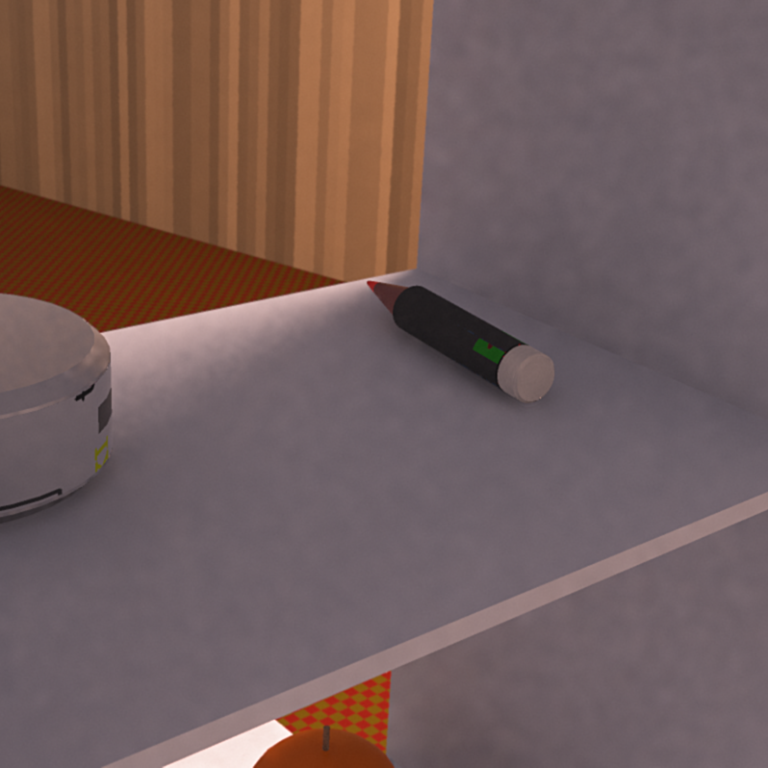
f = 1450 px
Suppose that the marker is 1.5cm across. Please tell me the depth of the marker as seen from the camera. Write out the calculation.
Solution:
Real span = 1.5 cm (your figure)
Opposite edges: (446, 355), (470, 313)
Span in pixels = sqrt((470 - 446)**2 + (355 - 313)**2) = 48 px
Depth = focal length * real span / span in pixels = 1450 * 1.5 / 48 = 45.3 cm
